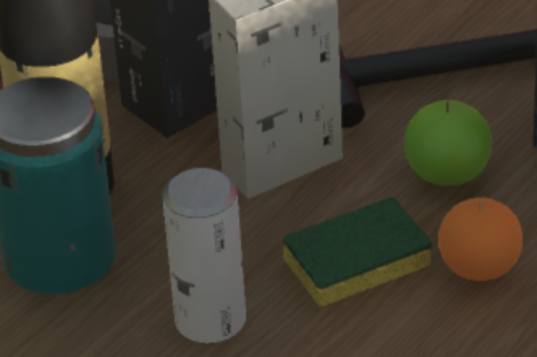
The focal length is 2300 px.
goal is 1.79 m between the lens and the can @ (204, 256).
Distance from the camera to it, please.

1.65 m.

